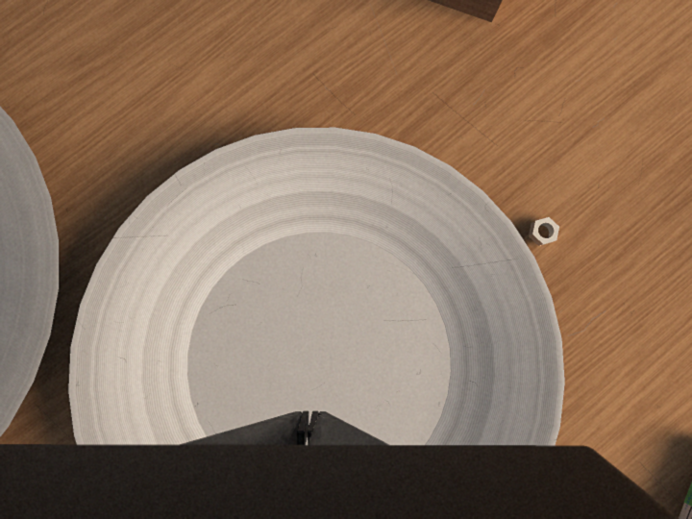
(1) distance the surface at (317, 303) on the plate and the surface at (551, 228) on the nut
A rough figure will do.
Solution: roughly 13 cm
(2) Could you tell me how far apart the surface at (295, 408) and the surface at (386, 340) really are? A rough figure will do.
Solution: roughly 6 cm
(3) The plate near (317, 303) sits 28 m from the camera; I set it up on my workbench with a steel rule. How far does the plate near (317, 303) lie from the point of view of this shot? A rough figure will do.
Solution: 28 m can't be right. It looks like about 28 cm.
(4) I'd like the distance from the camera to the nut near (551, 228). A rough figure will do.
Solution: roughly 28 cm
